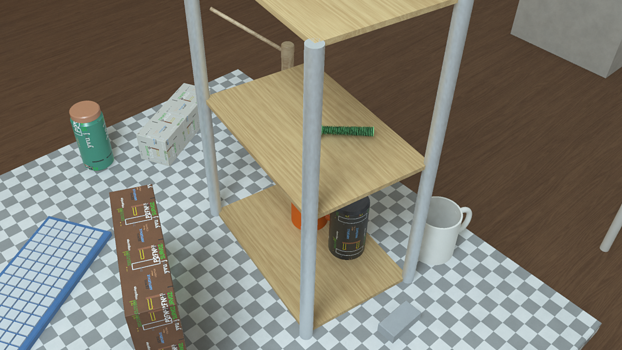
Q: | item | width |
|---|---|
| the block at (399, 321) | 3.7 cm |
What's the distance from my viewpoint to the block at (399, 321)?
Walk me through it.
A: Physical size = 3.7 cm (given)
Edge pixels: (391, 312), (407, 330)
Size in pixels = √((407 - 391)² + (330 - 312)²) = 24 px
Focal length ≈ 620 px
Distance = focal length × physical size / size in pixels = 620 × 3.7 / 24 = 95.6 cm
